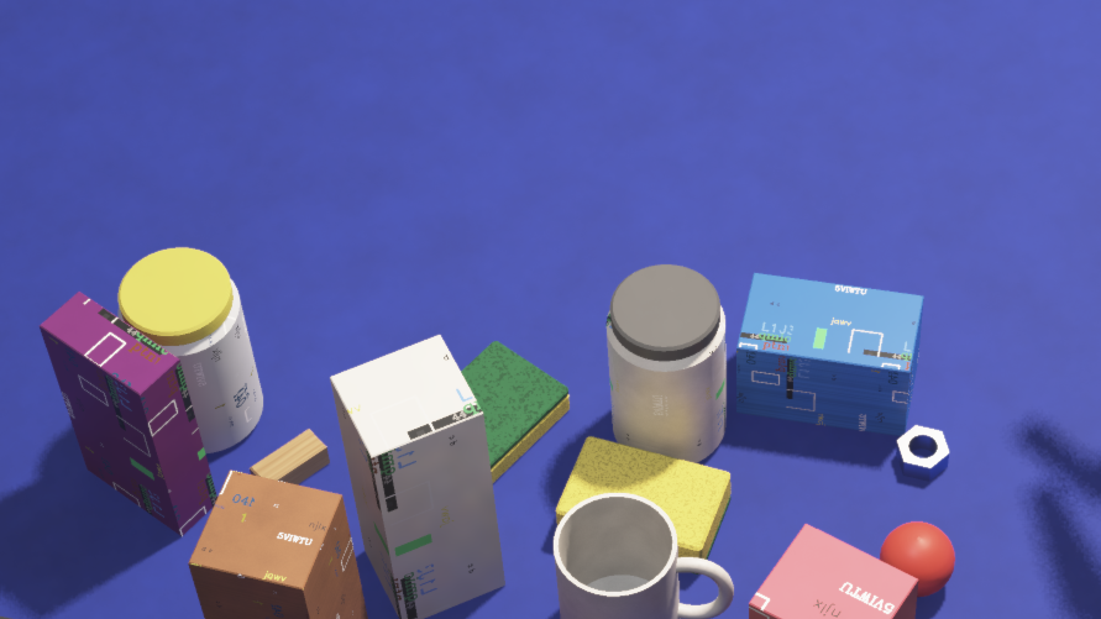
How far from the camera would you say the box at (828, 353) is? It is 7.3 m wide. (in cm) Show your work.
7.3 m can't be right, so I'll go by the picture.
Physical span ≈ 12.3 cm
Endpoints: (737, 341), (916, 366)
Apparent span = sqrt((916 - 737)^2 + (366 - 341)^2) = 181 px
Focal length ≈ 2770 px
Distance from the camera = focal length * physical span / apparent span = 2770 * 12.3 / 181 = 188.2 cm
